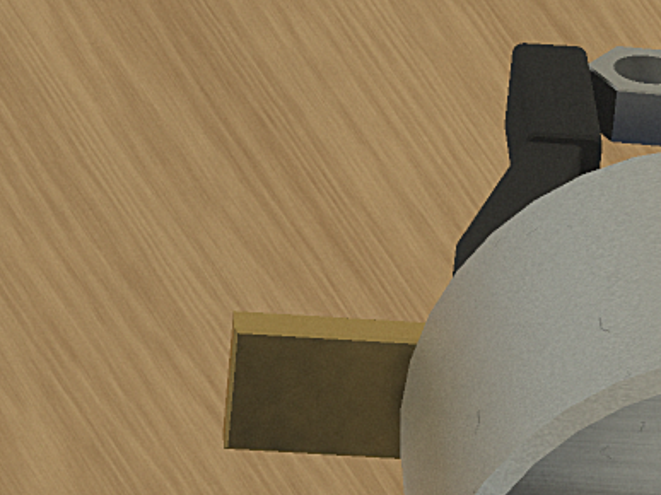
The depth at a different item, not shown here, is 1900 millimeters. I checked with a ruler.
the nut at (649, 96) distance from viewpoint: 934 millimeters
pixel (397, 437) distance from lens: 849 millimeters
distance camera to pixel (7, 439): 2463 millimeters
